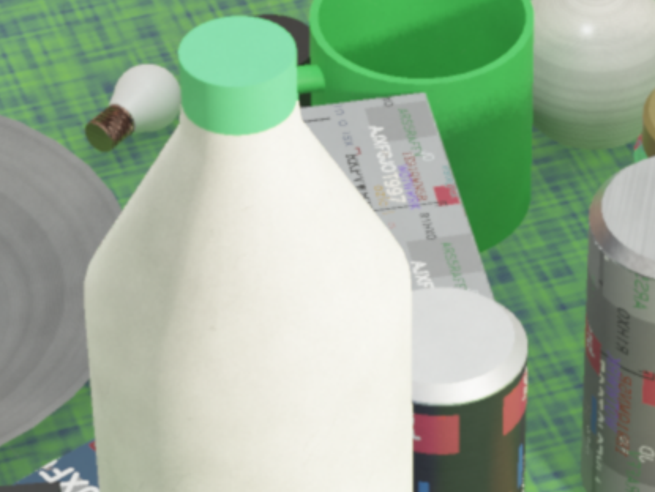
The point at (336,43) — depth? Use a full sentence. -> The camera is separated from the point at (336,43) by 1.391 m.
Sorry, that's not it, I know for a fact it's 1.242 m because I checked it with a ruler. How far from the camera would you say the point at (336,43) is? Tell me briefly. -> The scene depth at the point at (336,43) is 1.242 m.
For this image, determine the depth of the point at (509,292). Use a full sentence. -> Seen from the camera, the point at (509,292) lies at a depth of 1.219 m.
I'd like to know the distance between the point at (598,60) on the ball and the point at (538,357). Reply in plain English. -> Straight-line distance, the point at (598,60) on the ball to the point at (538,357): 0.107 m.
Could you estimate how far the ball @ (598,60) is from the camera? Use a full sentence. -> Seen from the camera, the ball @ (598,60) lies at a depth of 1.235 m.
